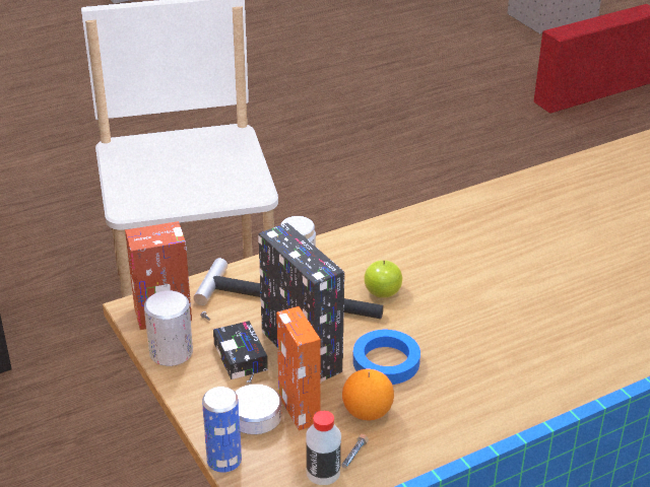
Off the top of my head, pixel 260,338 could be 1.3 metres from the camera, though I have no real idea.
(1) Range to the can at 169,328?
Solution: 1.86 metres
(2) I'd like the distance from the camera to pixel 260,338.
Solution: 1.98 metres
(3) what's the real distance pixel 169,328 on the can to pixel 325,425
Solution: 0.36 metres
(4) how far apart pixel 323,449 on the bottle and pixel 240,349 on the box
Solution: 0.3 metres
